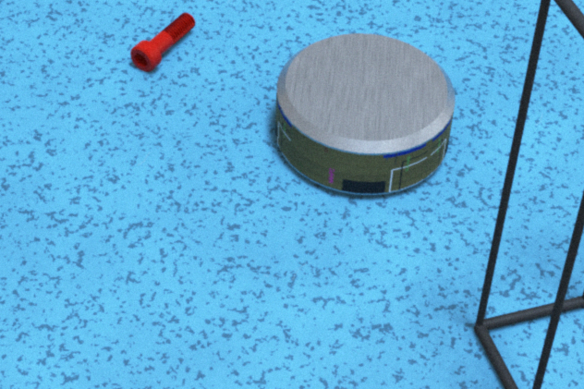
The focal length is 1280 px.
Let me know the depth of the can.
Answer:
Somewhere near 59.3 cm.
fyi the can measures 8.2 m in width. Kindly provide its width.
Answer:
It looks closer to 8.2 cm, so I'd double-check that 8.2 m.
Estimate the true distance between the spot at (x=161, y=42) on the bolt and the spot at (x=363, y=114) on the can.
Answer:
Around 12.7 cm.
